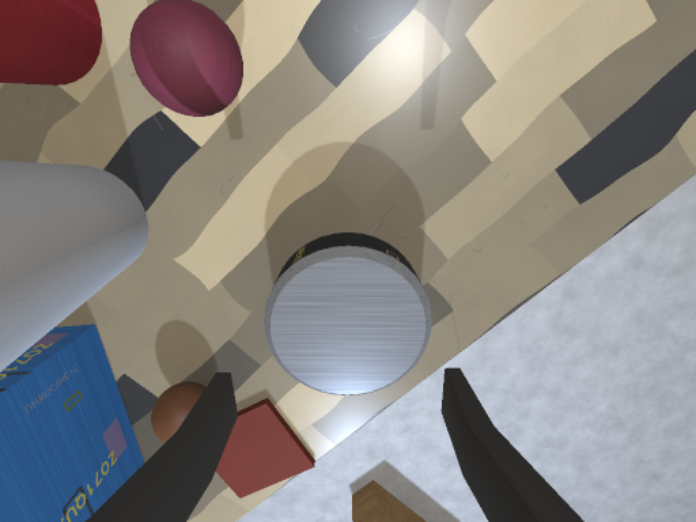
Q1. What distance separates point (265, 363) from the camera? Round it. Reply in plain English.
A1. It's about 22 cm away.

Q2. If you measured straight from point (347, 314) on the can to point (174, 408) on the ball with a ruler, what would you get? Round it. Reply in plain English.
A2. About 11 cm.

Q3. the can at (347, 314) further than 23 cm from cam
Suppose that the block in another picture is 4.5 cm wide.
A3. no

